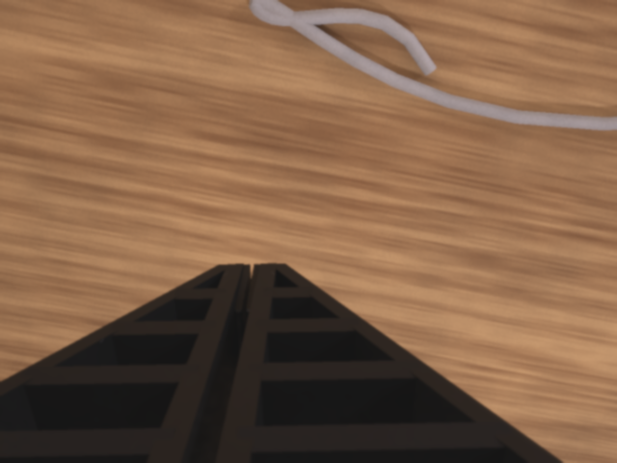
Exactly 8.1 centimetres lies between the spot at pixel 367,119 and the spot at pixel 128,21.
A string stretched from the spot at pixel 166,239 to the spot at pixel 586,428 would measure 19.6 centimetres.
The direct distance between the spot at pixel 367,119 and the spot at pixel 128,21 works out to 8.1 centimetres.
